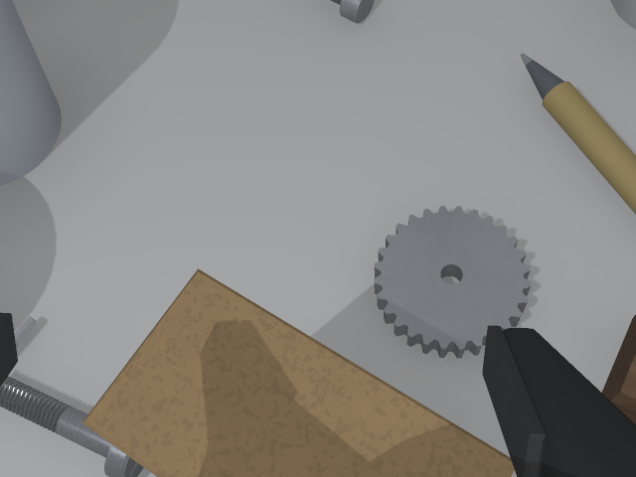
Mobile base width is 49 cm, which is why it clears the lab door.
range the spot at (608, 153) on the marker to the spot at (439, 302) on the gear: 8 cm
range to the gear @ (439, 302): 27 cm
